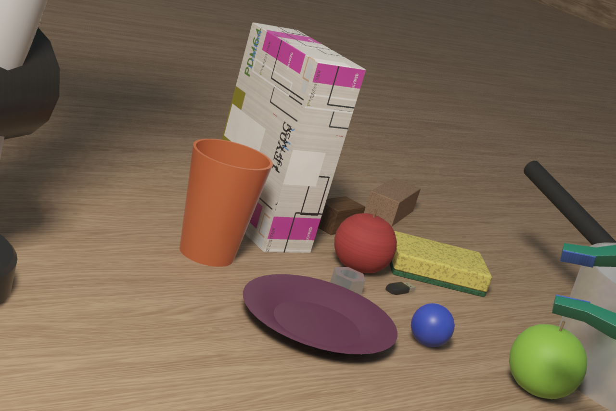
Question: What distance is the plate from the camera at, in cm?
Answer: 98.6

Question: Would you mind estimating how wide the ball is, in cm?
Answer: 4.2

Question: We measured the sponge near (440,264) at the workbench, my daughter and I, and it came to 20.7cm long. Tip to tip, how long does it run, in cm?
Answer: 20.7

